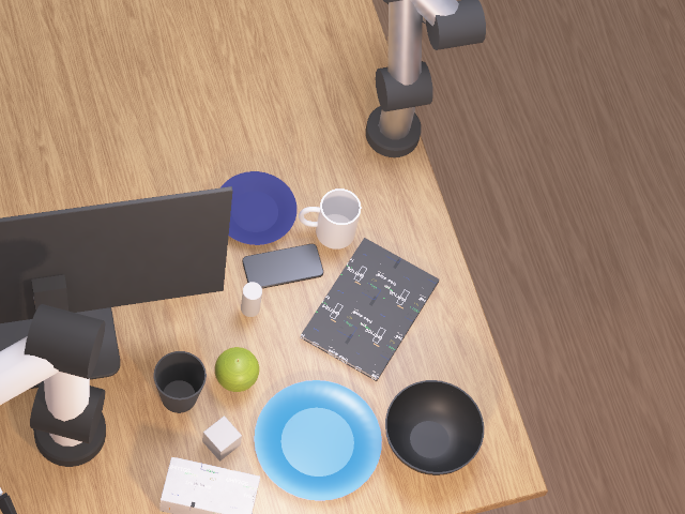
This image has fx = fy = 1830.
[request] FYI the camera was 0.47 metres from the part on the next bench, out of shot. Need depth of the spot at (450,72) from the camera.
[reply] It's 4.63 metres away.
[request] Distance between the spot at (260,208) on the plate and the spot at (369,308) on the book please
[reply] I'd say 0.29 metres.
